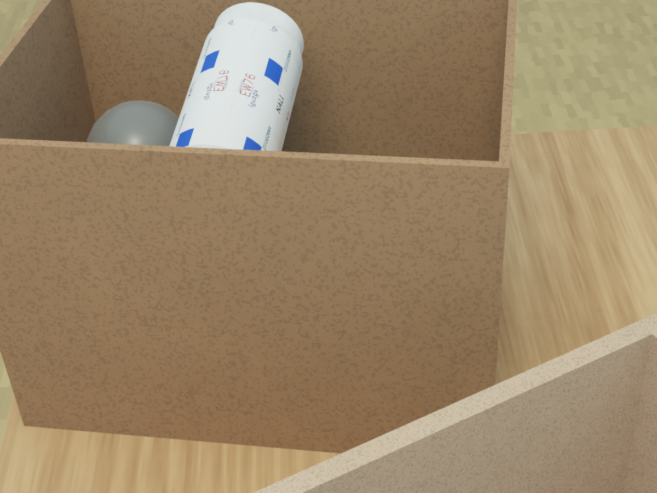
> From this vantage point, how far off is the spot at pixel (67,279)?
About 63.4 cm
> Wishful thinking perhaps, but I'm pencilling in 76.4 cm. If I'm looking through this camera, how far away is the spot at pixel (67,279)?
About 63.4 cm
